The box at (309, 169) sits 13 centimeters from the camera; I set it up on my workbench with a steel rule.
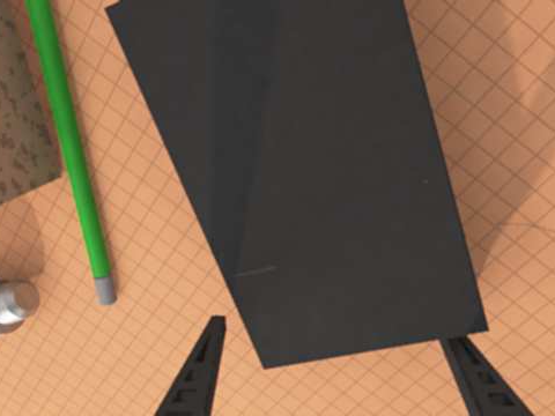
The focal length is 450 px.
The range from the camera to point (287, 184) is 13 centimeters.
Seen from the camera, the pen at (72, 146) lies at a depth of 16 centimeters.
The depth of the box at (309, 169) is 13 centimeters.
